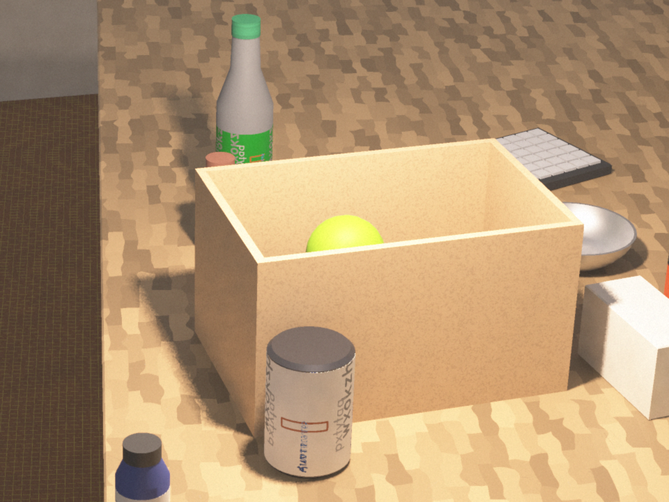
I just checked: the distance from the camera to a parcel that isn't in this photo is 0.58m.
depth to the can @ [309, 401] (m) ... 1.5
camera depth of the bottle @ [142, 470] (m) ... 1.4
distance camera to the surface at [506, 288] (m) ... 1.6
